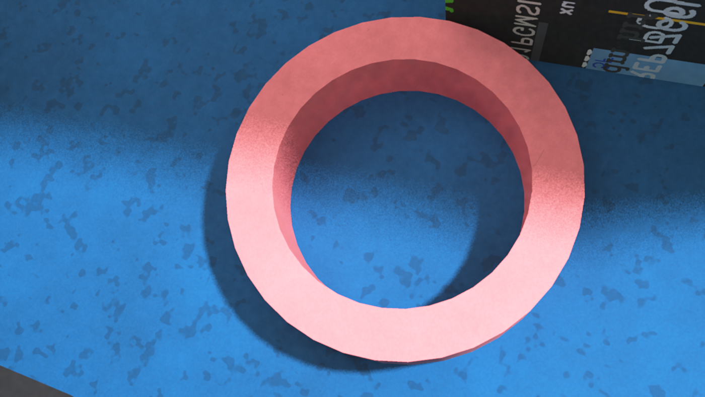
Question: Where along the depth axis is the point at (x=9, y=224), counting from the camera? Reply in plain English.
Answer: The depth of the point at (x=9, y=224) is 24.7 centimetres.

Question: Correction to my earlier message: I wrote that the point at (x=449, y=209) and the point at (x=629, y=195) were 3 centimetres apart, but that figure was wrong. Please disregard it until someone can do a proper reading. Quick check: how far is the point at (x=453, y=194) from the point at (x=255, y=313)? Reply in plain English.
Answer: The Euclidean distance from the point at (x=453, y=194) to the point at (x=255, y=313) measures 7.4 centimetres.

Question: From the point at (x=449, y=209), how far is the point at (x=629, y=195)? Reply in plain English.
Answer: Measured point to point, the point at (x=449, y=209) and the point at (x=629, y=195) are 5.6 centimetres apart.

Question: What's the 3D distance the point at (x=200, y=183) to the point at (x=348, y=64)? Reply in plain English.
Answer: As the crow flies, the point at (x=200, y=183) to the point at (x=348, y=64) is 6.6 centimetres.

